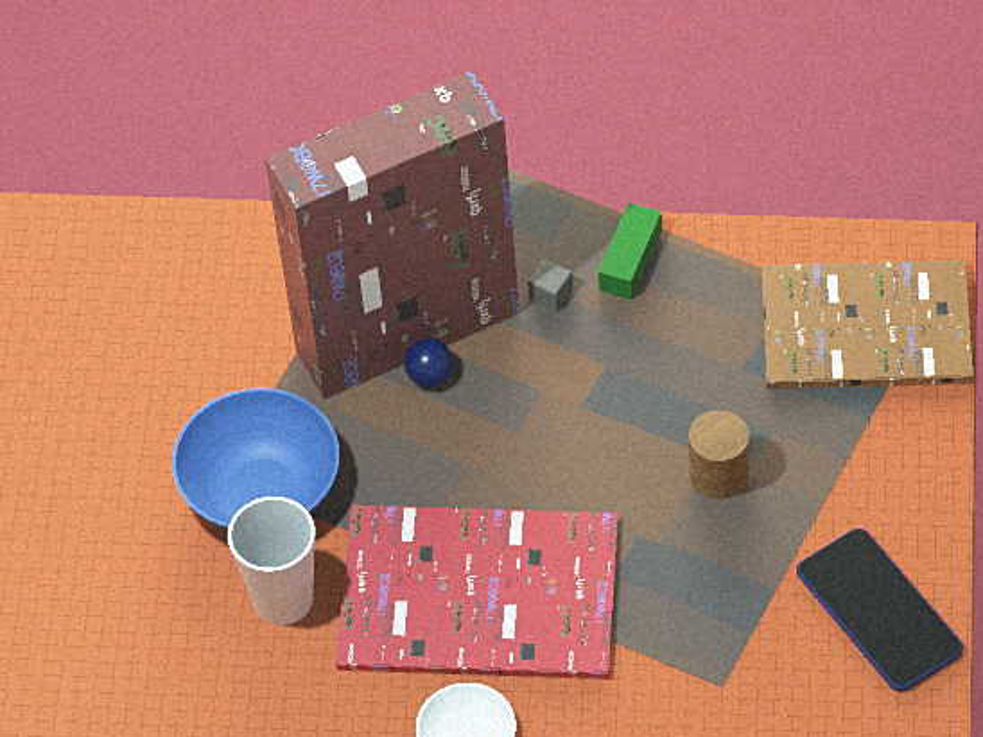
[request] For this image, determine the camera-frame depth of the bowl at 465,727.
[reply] 3.49 m
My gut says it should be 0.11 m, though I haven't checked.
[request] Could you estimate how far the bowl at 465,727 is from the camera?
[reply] 3.49 m
